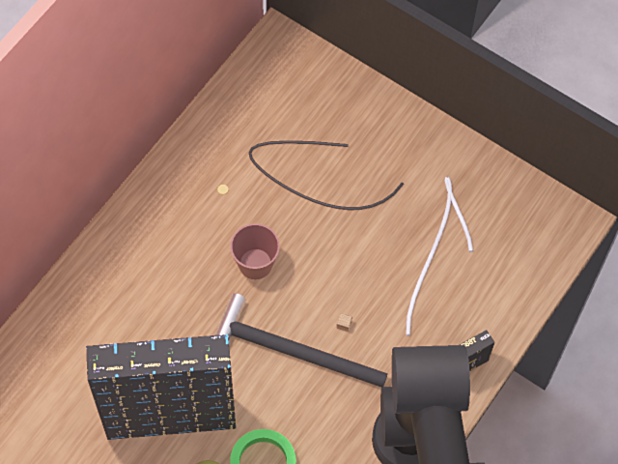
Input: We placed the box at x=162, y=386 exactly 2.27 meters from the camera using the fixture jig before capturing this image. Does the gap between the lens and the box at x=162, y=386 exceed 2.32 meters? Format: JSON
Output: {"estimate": false}
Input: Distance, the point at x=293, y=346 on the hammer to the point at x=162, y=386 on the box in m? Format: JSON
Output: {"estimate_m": 0.31}
